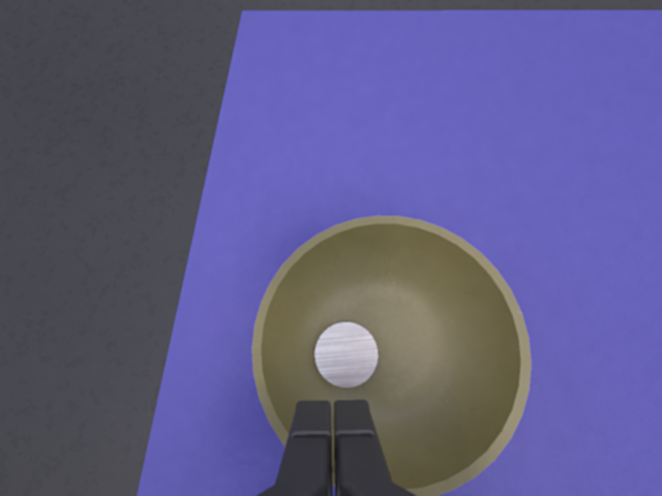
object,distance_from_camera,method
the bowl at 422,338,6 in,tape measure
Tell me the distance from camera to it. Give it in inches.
That's given as 6 in.
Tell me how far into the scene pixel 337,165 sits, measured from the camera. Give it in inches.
Depth: 7.3 in.
